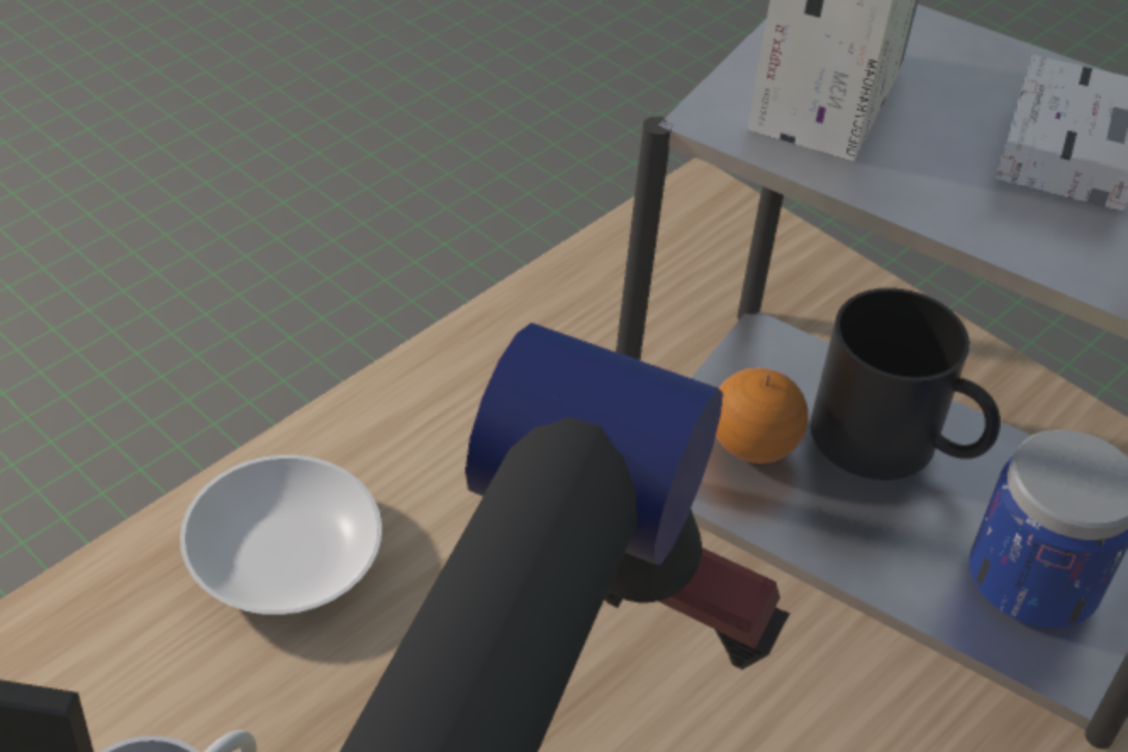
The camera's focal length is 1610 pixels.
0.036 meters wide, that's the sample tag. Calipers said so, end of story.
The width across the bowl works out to 0.129 meters.
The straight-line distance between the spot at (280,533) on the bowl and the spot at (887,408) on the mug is 0.405 meters.
